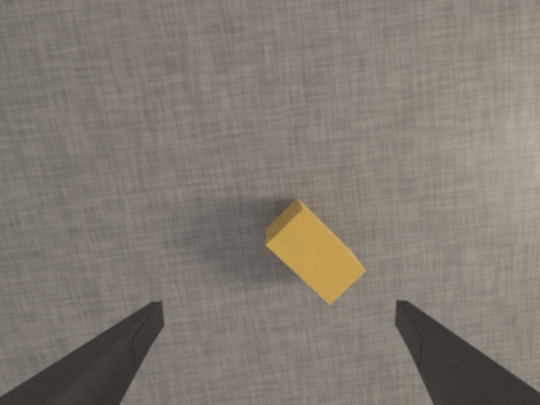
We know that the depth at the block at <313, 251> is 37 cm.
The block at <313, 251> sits 37 cm from the camera.
